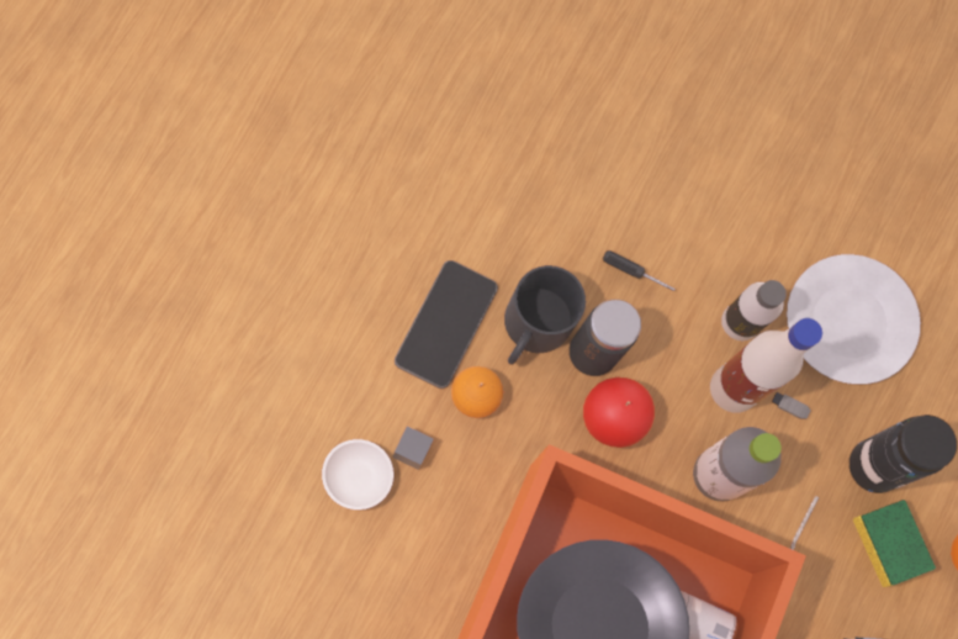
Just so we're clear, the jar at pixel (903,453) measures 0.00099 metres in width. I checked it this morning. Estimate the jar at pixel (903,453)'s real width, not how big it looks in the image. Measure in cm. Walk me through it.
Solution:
0.00099 metres can't be right, so I'll go by the picture.
Distance ≈ 140.7 cm
Edges: (892, 425), (913, 481)
Size in pixels = sqrt((913 - 892)^2 + (481 - 425)^2) = 60 px
Focal length ≈ 1290 px
True size = distance * size in pixels / focal length = 140.7 * 60 / 1290 = 6.5 cm
